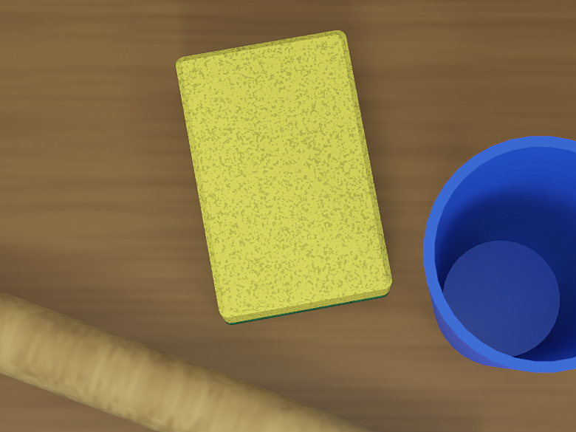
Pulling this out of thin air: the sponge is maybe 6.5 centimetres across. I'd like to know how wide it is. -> 5.6 centimetres
